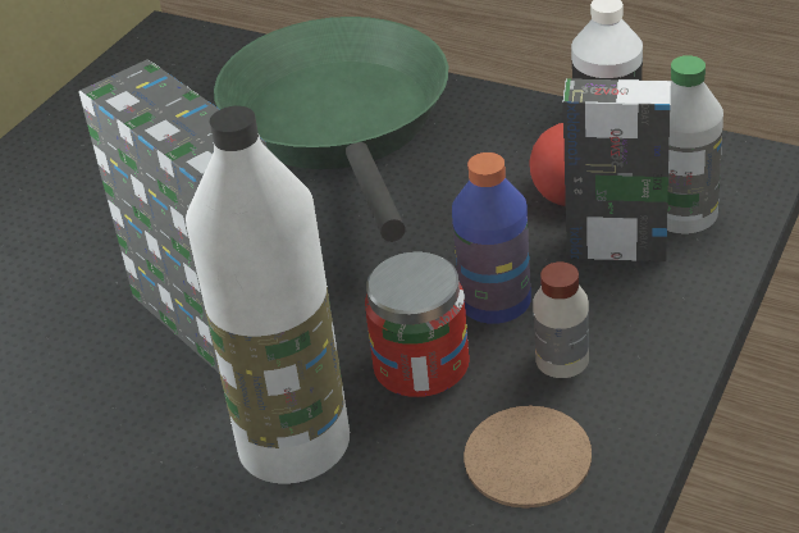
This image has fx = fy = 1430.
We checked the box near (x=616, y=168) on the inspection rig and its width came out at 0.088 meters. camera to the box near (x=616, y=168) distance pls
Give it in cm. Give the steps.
True size ~ 8.8 cm (given)
Endpoints: (564, 168), (667, 171)
Size in pixels = sqrt((667 - 564)**2 + (171 - 168)**2) = 103 px
Distance from the camera = focal length * true size / size in pixels = 1430 * 8.8 / 103 = 122.2 cm
